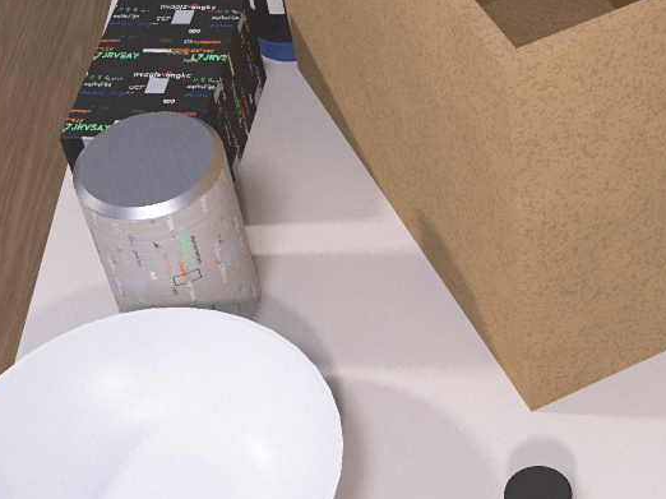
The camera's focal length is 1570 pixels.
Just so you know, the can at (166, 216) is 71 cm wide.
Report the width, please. Roughly 71 mm. The 71 cm figure must have the wrong number or unit.
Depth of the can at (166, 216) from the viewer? 733 mm
